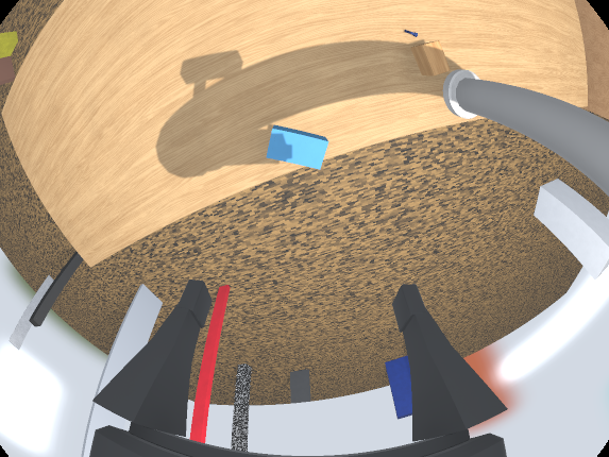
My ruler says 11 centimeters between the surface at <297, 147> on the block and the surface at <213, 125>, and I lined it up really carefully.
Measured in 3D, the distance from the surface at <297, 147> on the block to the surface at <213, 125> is 11 centimeters.
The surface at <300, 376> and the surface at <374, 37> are 223.9 centimeters apart.
